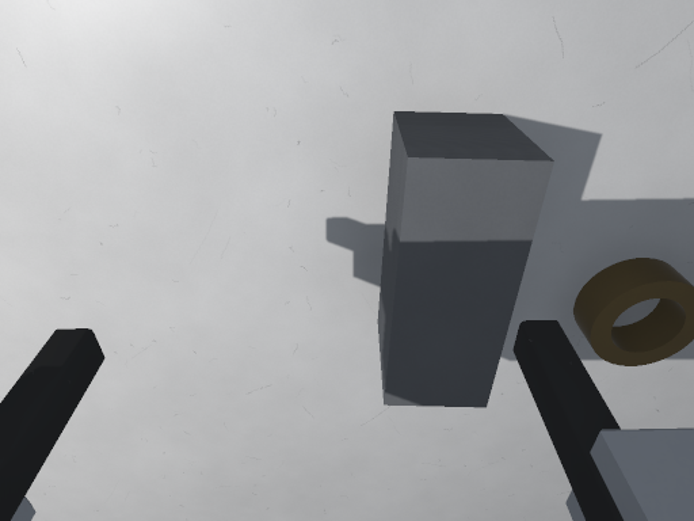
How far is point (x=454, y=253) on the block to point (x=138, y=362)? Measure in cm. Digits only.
18.9
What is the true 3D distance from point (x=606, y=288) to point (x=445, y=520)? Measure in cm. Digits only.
22
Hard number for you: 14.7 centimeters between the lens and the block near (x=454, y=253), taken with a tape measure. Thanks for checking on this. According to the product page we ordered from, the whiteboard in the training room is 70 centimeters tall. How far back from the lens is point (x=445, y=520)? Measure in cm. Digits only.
32.8
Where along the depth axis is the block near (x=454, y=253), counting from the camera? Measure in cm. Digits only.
14.7
